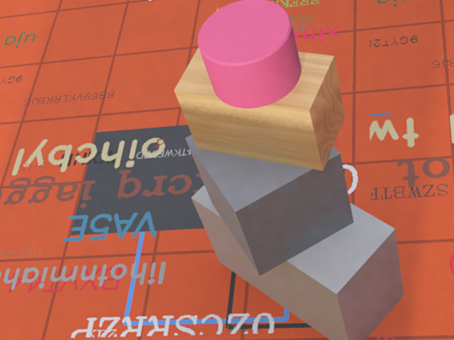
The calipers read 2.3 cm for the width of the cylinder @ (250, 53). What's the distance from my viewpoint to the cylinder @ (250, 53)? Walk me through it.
Actual span = 2.3 cm (from the question)
Edge pixels: (206, 68), (294, 39)
Span in the image = sqrt((294 - 206)**2 + (68 - 39)**2) = 93 px
Focal length ~ 840 px
Depth = focal length * actual span / span in the image = 840 * 2.3 / 93 = 20.8 cm
